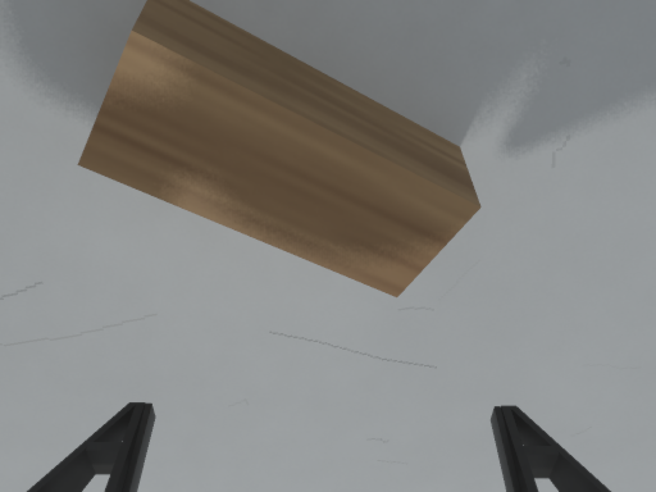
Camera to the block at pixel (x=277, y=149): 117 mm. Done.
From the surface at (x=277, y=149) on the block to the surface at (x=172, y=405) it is 120 mm.
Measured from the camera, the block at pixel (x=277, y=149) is 117 mm away.
